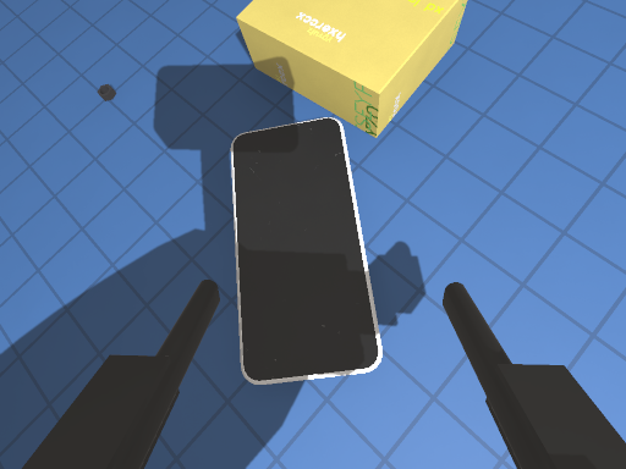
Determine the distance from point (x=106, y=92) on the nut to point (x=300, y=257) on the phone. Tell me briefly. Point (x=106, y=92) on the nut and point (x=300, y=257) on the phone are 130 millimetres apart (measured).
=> Straight line: 130 millimetres.
